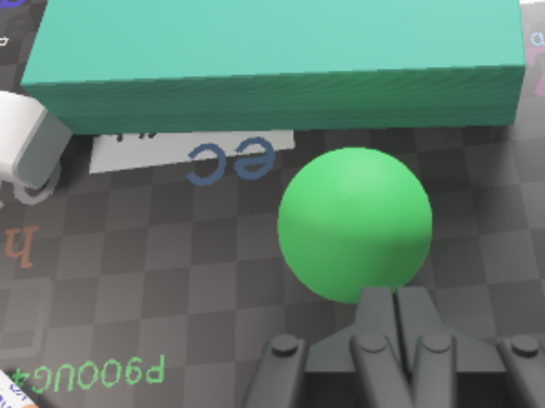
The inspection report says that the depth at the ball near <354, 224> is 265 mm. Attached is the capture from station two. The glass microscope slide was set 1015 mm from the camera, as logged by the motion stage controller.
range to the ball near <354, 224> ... 265 mm
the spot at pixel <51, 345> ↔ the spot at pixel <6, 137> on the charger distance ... 125 mm
